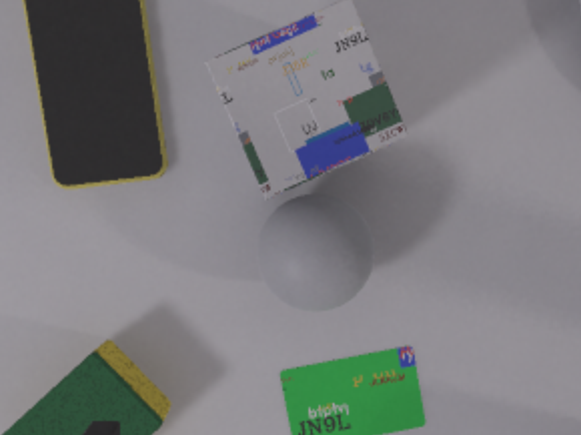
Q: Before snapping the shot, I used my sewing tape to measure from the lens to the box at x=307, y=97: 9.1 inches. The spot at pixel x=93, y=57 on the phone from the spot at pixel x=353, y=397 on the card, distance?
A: 8.2 inches
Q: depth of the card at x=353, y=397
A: 12.3 inches
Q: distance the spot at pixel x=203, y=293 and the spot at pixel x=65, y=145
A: 3.8 inches
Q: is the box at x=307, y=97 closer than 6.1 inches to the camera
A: No
